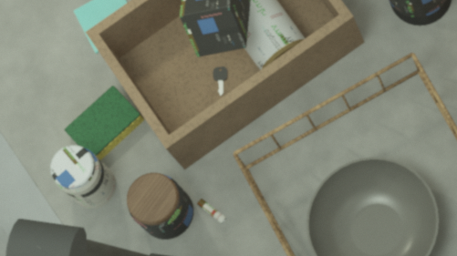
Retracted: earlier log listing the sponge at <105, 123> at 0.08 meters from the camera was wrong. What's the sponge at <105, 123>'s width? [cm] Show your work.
Depth ≈ 287.9 cm
Opposite edges: (80, 146), (128, 102)
Size in the image = sqrt((128 - 80)^2 + (146 - 102)^2) = 65 px
Focal length ≈ 2120 px
Real size = depth * size in the image / focal length = 287.9 * 65 / 2120 = 8.8 cm
